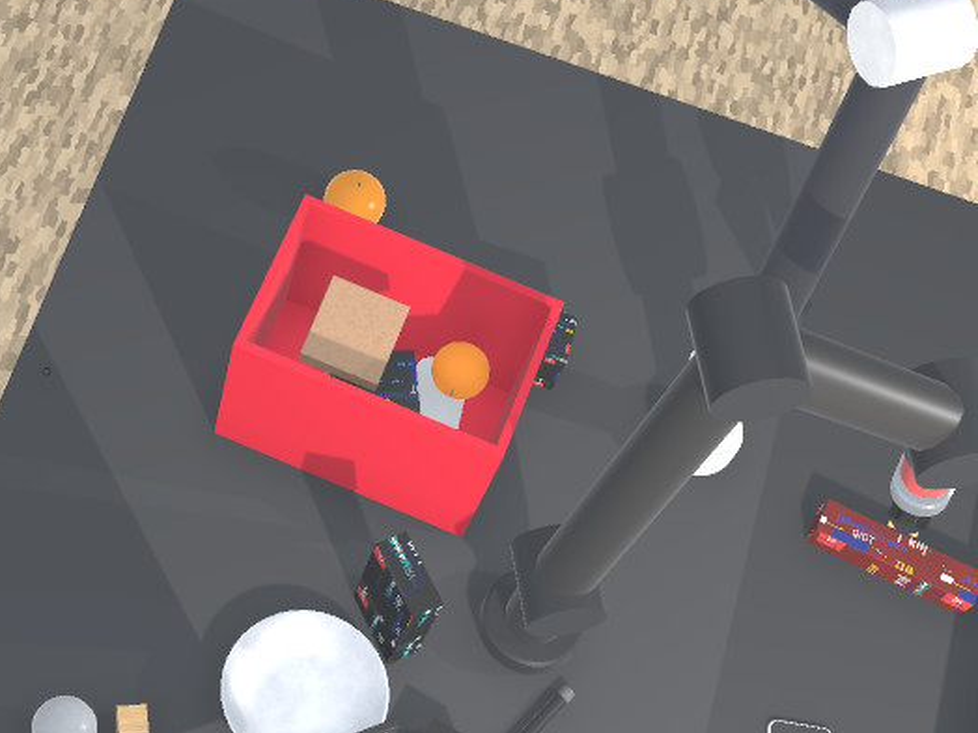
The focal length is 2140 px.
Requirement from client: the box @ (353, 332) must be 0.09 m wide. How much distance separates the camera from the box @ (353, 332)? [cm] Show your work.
True size ≈ 8.6 cm
Edges: (316, 317), (391, 348)
Size in the image = √((391 - 316)² + (348 - 317)²) = 81 px
Depth = focal length × true size / size in the image = 2140 × 8.6 / 81 = 227.2 cm
